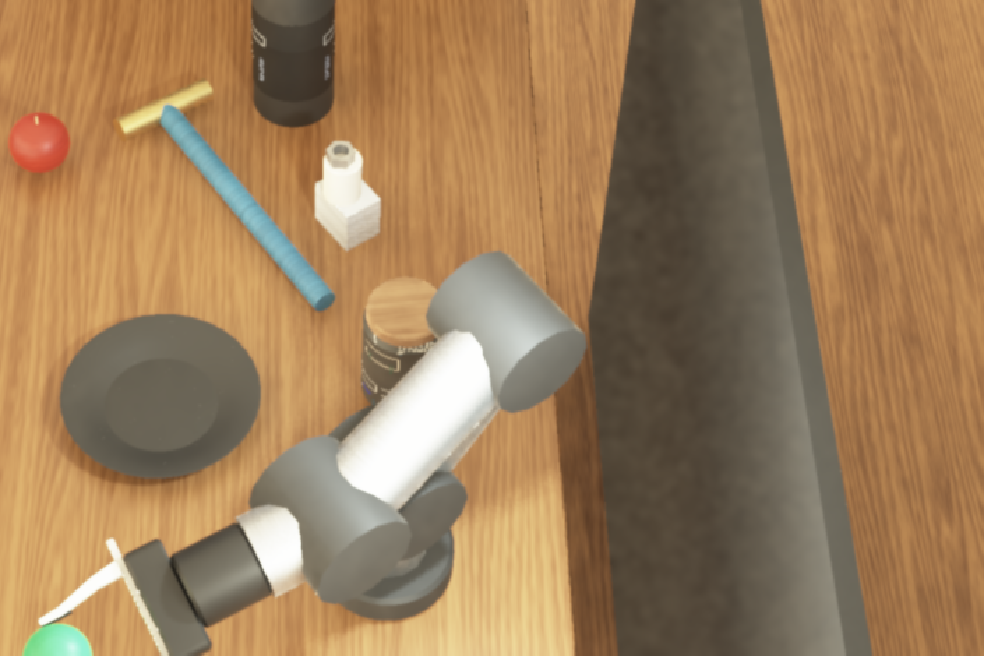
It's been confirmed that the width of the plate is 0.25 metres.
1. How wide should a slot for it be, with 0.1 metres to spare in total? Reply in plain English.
Going by the figure you gave, it's 0.35 metres.
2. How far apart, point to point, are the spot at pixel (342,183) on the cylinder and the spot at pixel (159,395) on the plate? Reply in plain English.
Going straight from the spot at pixel (342,183) on the cylinder to the spot at pixel (159,395) on the plate covers 0.36 metres.
